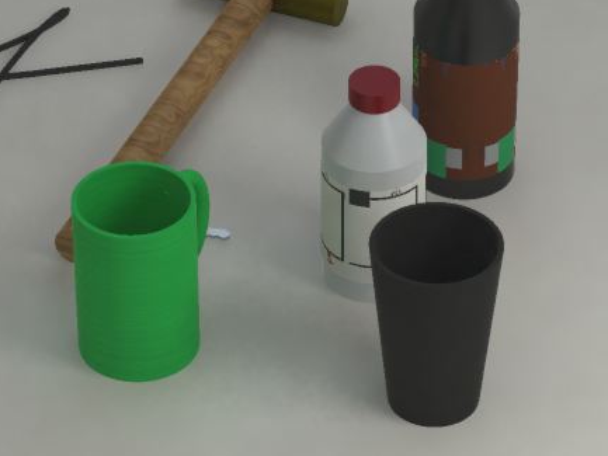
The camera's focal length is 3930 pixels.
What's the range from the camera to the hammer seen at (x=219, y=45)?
2.48 meters.
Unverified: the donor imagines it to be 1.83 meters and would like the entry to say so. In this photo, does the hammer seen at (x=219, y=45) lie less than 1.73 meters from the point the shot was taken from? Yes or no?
No.
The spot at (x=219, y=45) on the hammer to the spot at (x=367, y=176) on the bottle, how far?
0.25 meters.
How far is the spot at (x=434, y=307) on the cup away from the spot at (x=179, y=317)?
0.17 meters.
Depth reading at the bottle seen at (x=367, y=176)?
2.26 meters.
